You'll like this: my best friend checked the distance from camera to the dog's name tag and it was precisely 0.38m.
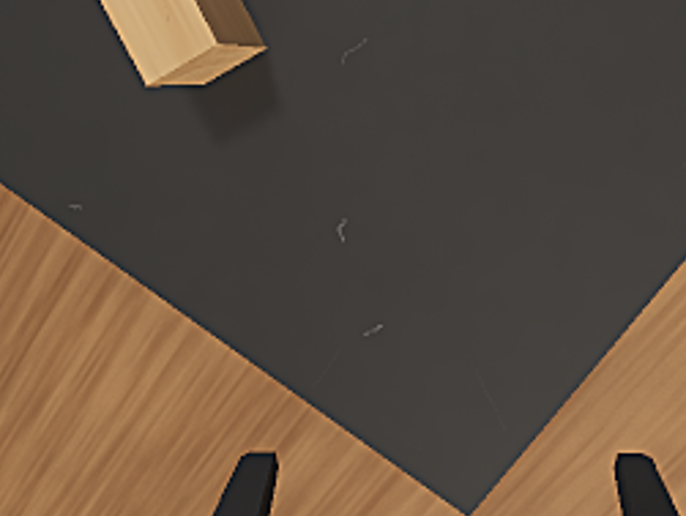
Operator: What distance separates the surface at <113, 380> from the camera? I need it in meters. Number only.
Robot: 0.31
